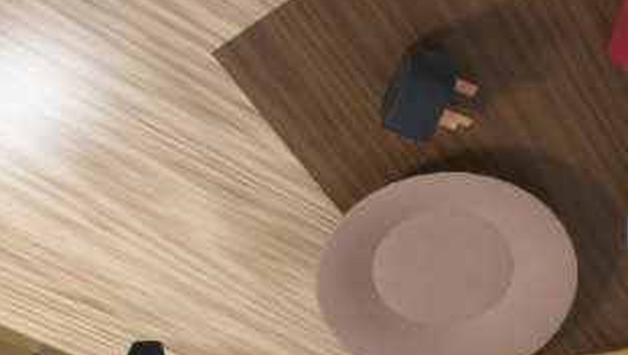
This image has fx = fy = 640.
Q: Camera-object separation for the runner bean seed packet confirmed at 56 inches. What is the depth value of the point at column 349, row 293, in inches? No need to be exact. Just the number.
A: 16
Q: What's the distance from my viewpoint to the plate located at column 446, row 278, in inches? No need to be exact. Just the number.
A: 16
